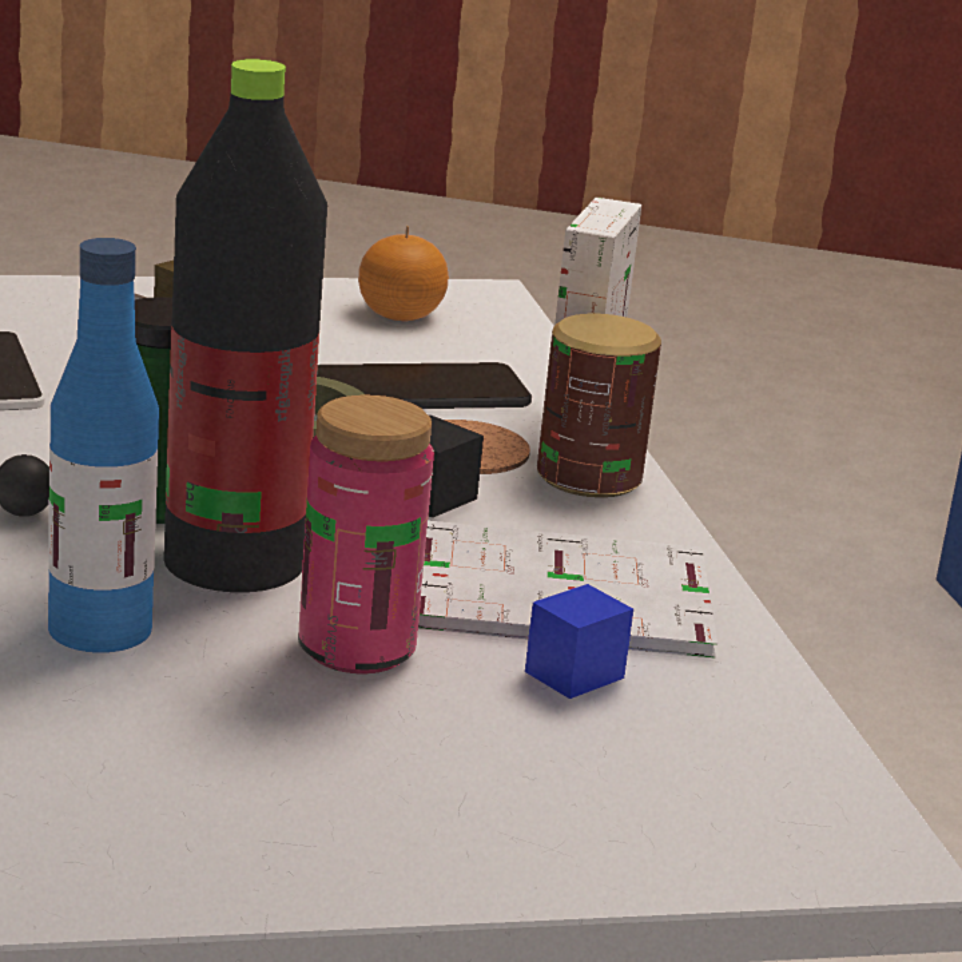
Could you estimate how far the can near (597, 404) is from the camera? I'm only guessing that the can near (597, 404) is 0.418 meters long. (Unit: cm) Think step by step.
Physical size ~ 12.5 cm
Opposite edges: (585, 496), (609, 315)
Size in the image = sqrt((609 - 585)**2 + (496 - 315)**2) = 183 px
Focal length ~ 2070 px
Depth = focal length * physical size / size in the image = 2070 * 12.5 / 183 = 141.4 cm
